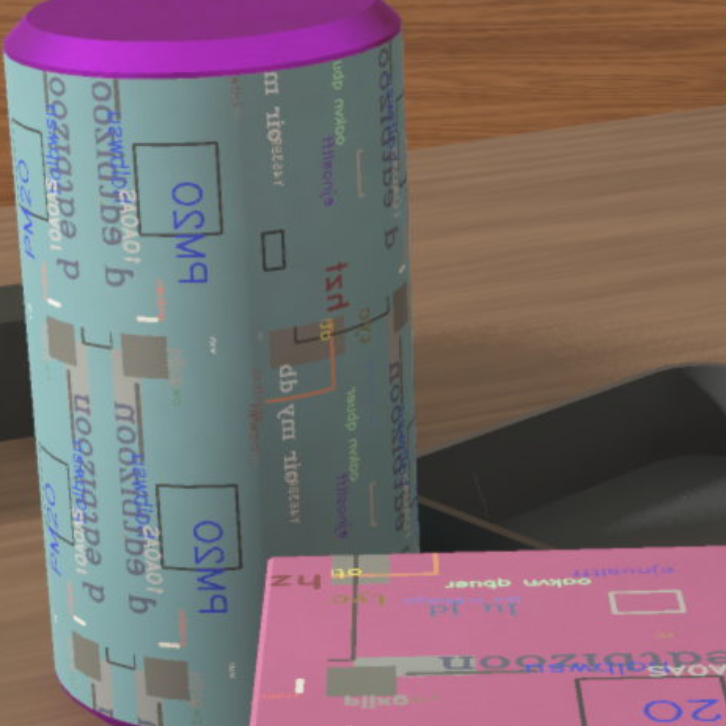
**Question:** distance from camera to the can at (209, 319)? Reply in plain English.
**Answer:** The distance between the lens and the can at (209, 319) is 394 millimetres.

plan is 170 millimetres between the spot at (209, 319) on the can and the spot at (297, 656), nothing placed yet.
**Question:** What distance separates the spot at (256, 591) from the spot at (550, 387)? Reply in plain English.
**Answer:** The 3D distance between the spot at (256, 591) and the spot at (550, 387) comes to 192 millimetres.

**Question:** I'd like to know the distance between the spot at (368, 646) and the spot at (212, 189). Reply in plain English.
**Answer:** The straight-line distance between the spot at (368, 646) and the spot at (212, 189) is 100 millimetres.

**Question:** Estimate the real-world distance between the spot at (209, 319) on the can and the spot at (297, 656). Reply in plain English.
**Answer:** The vector from the spot at (209, 319) on the can to the spot at (297, 656) has a length of 95 millimetres.

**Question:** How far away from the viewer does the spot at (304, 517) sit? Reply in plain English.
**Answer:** Along the camera's viewing axis, the spot at (304, 517) is 409 millimetres out.

